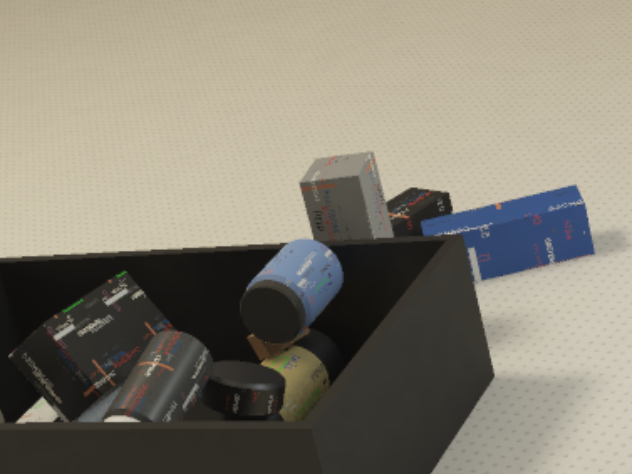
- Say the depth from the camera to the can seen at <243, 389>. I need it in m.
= 1.91
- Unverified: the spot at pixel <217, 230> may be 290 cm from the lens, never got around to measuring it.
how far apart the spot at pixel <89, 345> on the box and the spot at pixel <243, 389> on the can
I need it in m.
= 0.17
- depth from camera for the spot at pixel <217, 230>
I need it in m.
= 2.69
